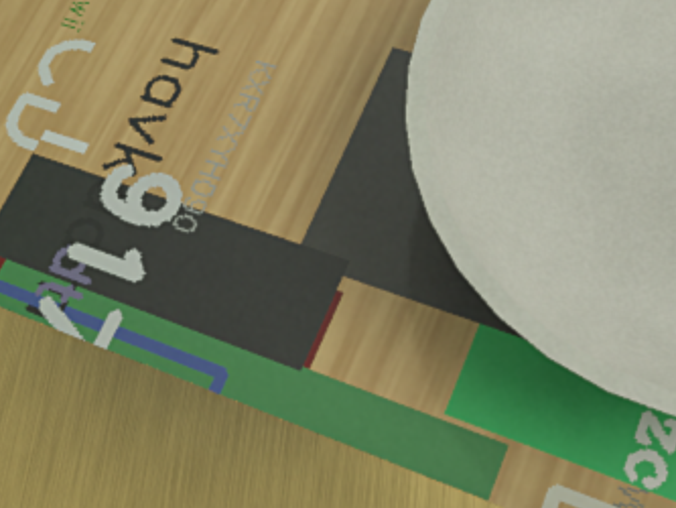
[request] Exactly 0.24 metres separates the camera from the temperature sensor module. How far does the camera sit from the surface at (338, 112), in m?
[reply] 0.169 metres.
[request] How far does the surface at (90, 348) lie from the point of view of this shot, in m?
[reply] 0.16 metres.
